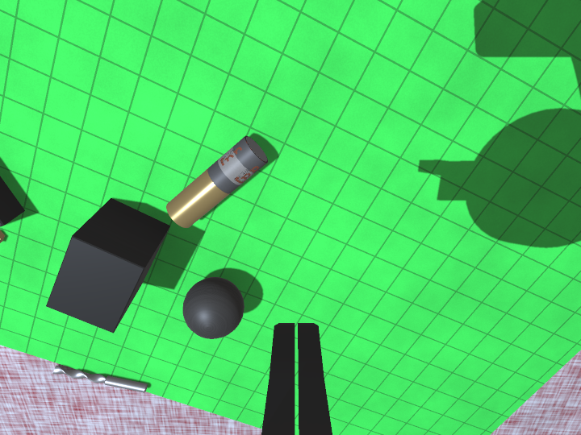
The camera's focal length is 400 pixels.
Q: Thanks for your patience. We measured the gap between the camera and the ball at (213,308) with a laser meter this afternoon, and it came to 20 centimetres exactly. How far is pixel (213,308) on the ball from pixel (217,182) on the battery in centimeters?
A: 6.4
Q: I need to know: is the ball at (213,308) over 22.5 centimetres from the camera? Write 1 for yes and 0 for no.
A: 0
